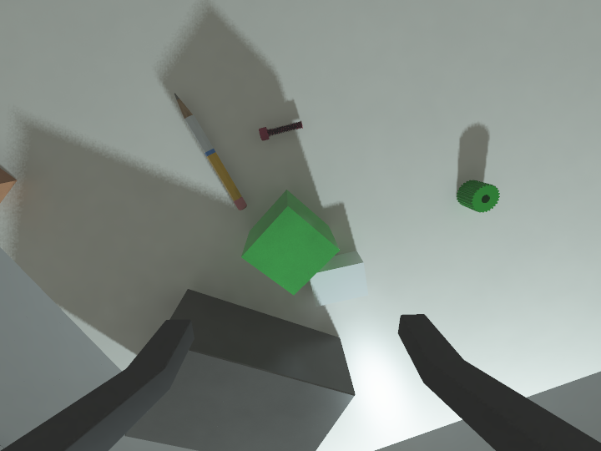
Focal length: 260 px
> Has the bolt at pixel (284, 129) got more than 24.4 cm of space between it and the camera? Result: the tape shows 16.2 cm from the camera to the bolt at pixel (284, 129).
No.
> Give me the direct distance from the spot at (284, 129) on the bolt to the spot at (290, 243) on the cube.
7.1 cm
